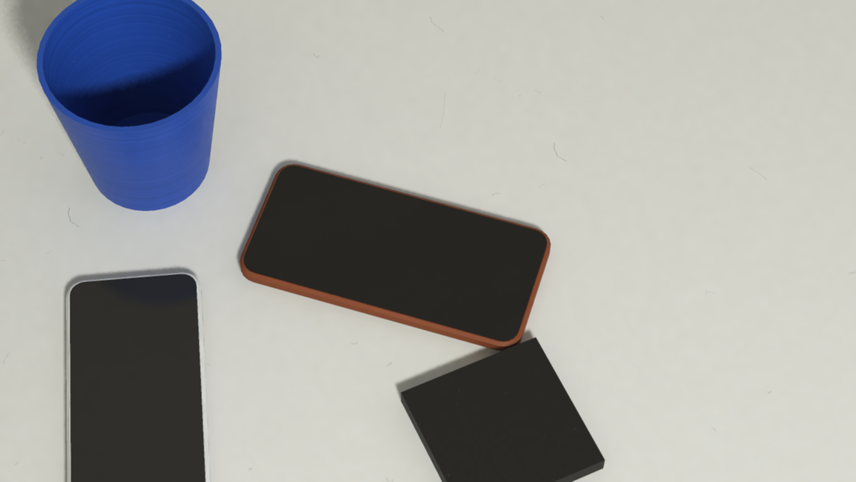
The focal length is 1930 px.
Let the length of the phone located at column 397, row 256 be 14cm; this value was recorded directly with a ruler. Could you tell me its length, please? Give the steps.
Physical size ≈ 14.0 cm, as given
No estimate is needed, so the answer is 14.0 cm.
